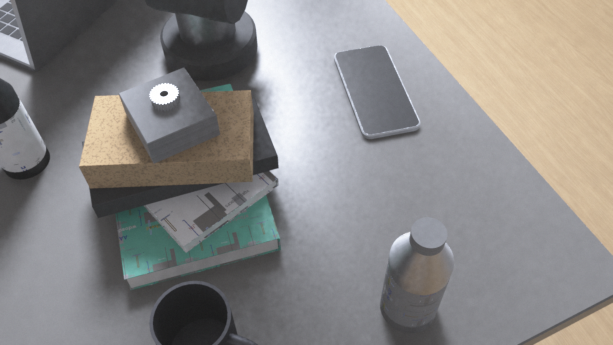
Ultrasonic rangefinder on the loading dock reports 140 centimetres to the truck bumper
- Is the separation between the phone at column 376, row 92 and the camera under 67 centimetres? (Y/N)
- N
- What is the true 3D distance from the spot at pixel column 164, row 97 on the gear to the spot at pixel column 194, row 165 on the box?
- ~7.4 centimetres
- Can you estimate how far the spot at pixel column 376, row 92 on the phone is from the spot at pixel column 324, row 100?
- ~6.8 centimetres
